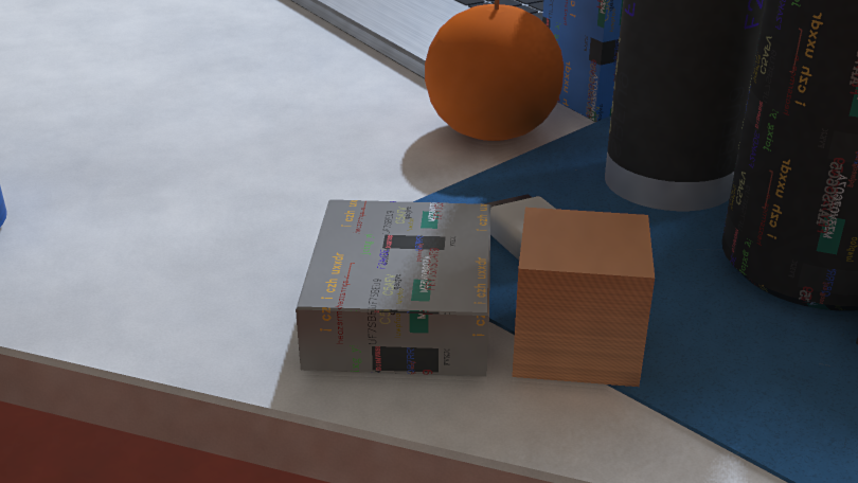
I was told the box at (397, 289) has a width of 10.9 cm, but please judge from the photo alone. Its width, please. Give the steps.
Distance ≈ 37.0 cm
Endpoints: (303, 284), (488, 290)
Span in the image = √((488 − 303)² + (290 − 284)²) = 185 px
Focal length ≈ 1020 px
Physical span = distance × span in the image ÷ focal length = 37.0 × 185 ÷ 1020 = 6.7 cm
